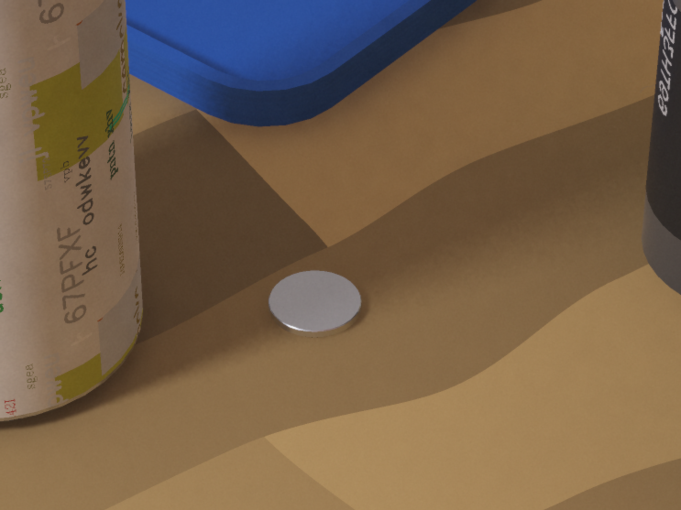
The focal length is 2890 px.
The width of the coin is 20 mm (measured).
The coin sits 631 mm from the camera.
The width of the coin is 20 mm.
